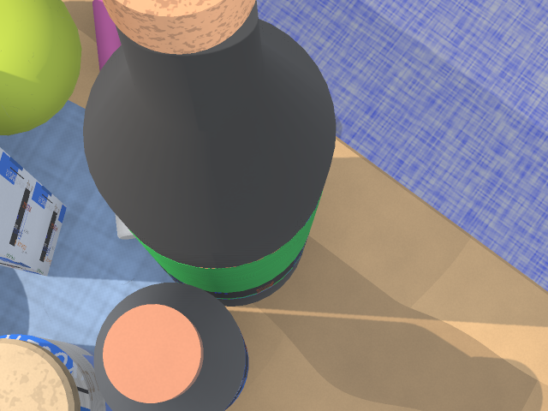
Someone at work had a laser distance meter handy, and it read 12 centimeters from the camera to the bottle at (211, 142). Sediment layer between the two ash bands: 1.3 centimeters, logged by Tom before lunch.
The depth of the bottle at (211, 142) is 12 centimeters.
